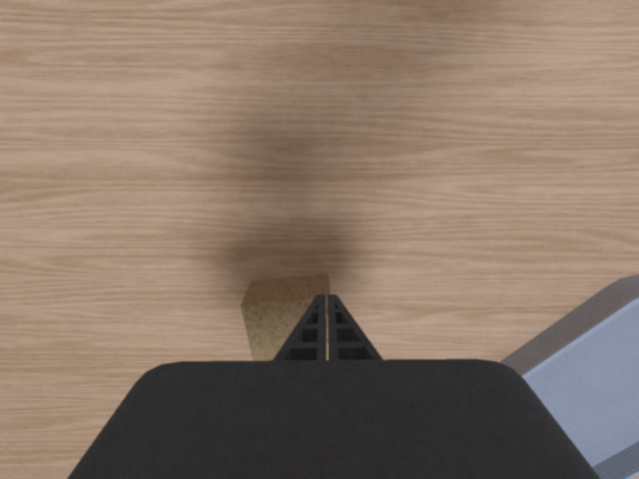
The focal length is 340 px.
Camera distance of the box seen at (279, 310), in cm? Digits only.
21.6
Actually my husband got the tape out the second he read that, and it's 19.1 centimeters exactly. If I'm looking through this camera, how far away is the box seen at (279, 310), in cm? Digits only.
19.1
